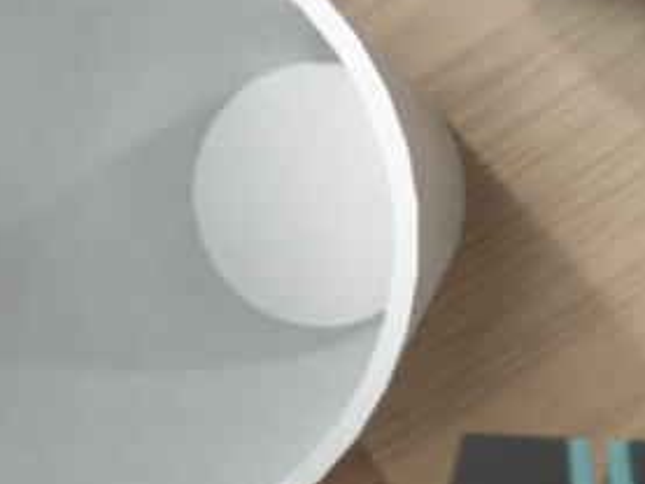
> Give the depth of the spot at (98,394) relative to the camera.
It's roughly 226 millimeters from the lens.
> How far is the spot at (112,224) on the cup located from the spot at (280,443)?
Looks like 76 millimeters.
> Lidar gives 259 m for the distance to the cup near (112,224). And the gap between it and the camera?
About 259 millimeters, going by the photo. Is 259 m a typo?
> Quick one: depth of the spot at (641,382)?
269 millimeters, roughly.
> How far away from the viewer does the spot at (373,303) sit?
Somewhere near 280 millimeters.
